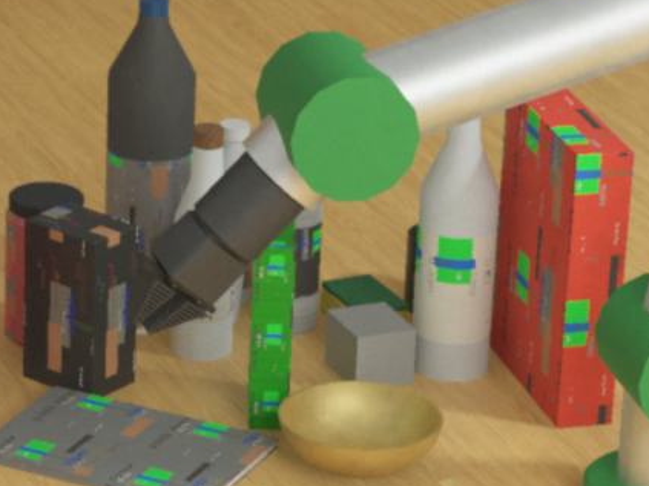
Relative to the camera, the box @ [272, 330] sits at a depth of 323 cm.
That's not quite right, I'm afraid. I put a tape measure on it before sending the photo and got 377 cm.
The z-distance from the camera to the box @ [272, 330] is 377 cm.
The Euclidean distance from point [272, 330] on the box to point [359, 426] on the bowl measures 14 cm.
